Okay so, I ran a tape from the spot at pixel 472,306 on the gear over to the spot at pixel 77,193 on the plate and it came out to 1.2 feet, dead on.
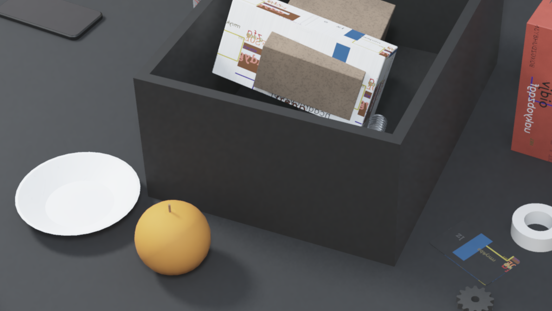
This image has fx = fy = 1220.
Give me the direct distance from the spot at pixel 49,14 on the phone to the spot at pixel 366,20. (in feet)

1.3 feet

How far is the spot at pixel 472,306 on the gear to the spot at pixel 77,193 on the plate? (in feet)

1.2 feet

